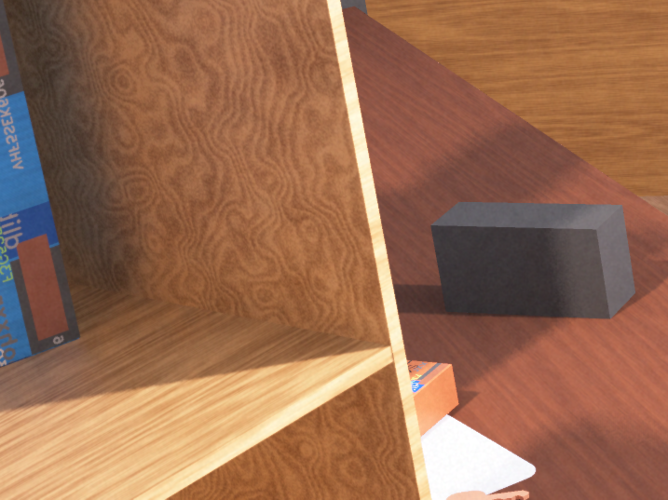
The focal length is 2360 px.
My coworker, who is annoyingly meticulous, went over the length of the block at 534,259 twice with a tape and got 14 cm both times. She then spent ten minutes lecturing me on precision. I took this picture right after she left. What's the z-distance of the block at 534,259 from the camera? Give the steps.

Actual size = 14.0 cm (from the question)
Opposite edges: (436, 258), (630, 262)
Size in pixels = √((630 - 436)² + (262 - 258)²) = 194 px
Depth = focal length · actual size / size in pixels = 2360 · 14.0 / 194 = 170.3 cm
